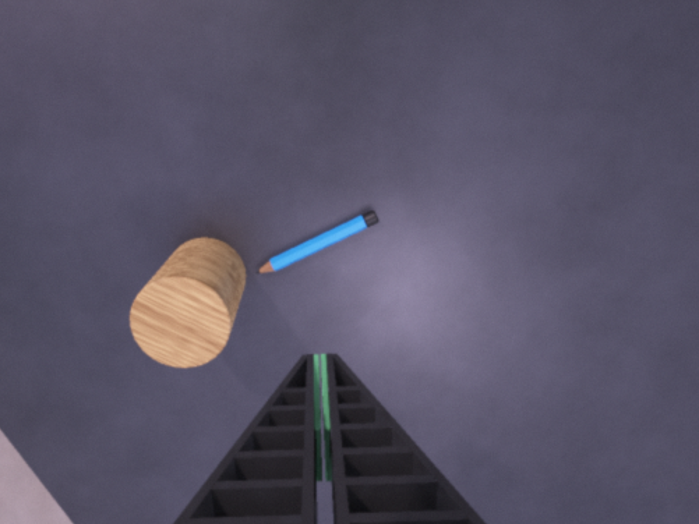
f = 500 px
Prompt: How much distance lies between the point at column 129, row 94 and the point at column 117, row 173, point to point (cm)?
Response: 4.9 centimeters

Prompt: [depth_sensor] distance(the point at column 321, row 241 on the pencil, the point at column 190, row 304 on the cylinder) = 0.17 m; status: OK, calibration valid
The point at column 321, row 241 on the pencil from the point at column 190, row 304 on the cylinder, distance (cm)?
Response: 17 centimeters

